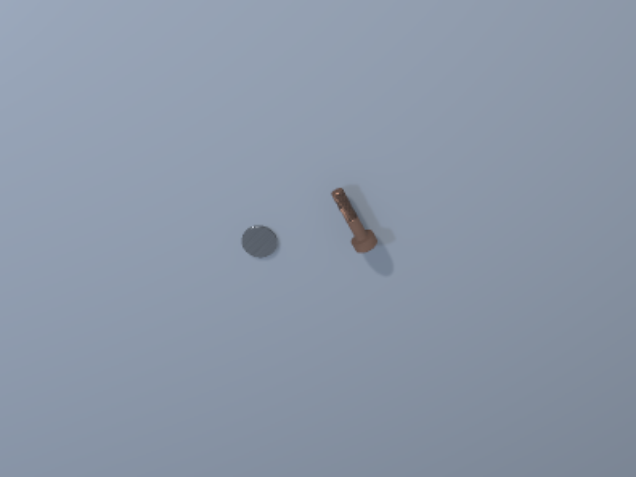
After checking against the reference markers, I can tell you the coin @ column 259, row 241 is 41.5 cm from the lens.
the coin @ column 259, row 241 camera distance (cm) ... 41.5
